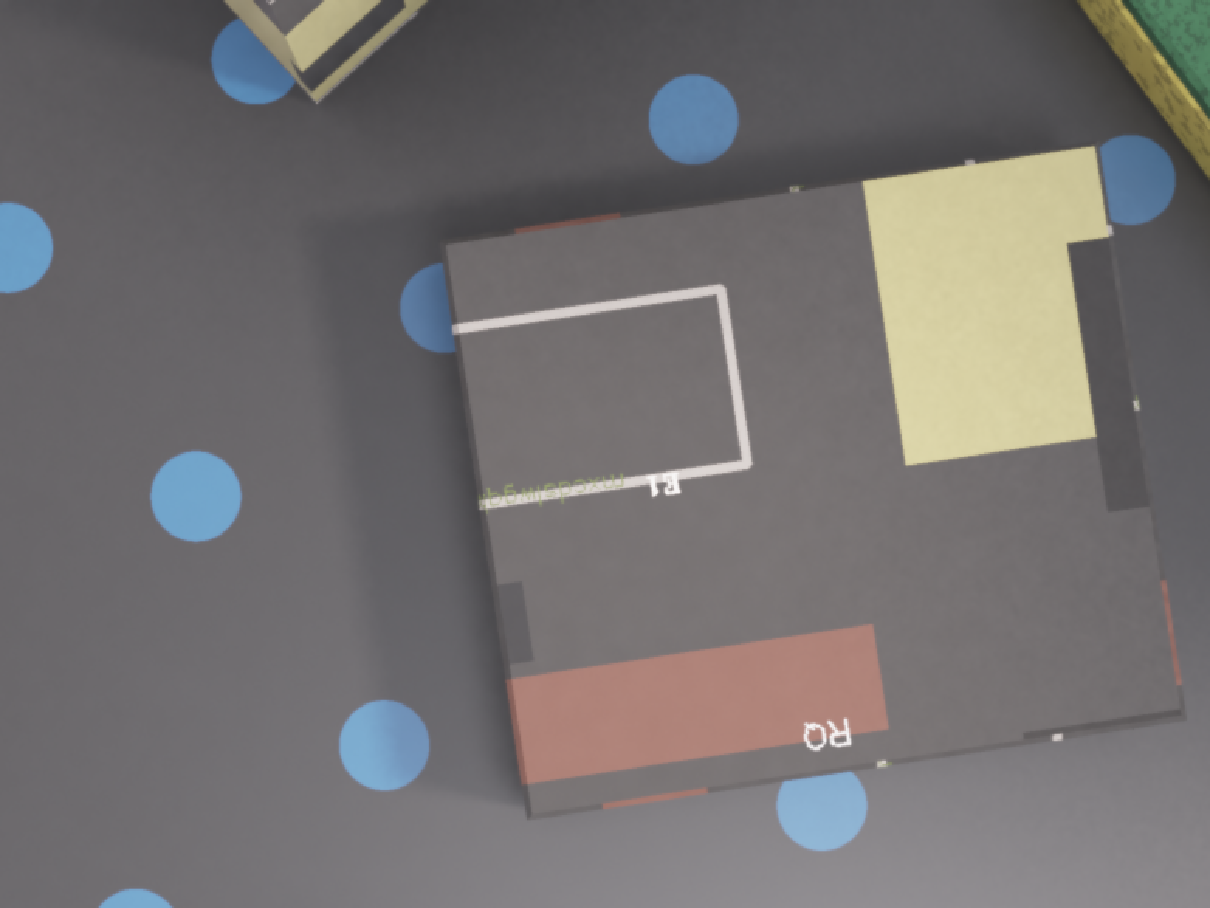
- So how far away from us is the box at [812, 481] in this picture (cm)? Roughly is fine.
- 44 cm
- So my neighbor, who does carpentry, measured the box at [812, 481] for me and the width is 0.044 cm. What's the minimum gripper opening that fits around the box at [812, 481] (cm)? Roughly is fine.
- 0.044 cm can't be right. It looks like about 9 cm.
